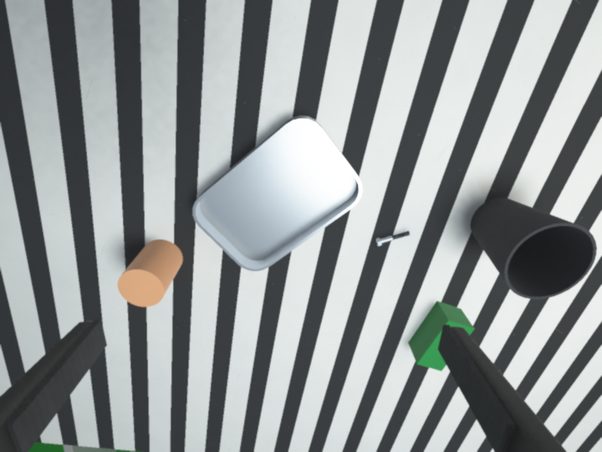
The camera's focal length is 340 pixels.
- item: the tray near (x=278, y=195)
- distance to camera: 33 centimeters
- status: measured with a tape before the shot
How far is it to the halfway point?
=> 16.5 centimeters
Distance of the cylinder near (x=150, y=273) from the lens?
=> 30.2 centimeters
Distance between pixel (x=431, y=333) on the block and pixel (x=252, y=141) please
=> 28.3 centimeters
